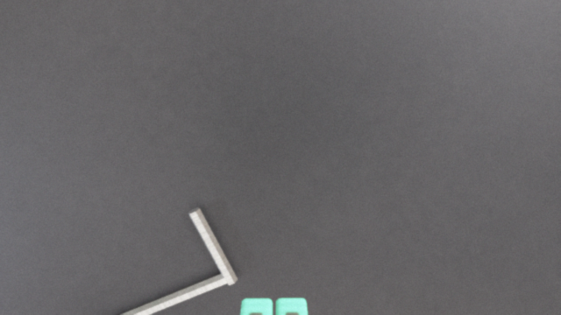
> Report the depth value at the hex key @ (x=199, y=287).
14.9 centimetres
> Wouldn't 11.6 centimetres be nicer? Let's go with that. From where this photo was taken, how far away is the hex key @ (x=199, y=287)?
14.9 centimetres
